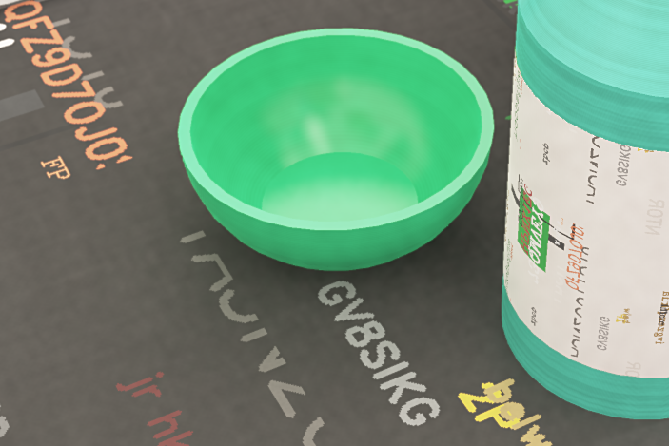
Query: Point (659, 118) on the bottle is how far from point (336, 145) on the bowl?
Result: Straight line: 0.144m.
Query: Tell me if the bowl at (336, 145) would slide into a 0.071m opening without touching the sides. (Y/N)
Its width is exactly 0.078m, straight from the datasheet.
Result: N
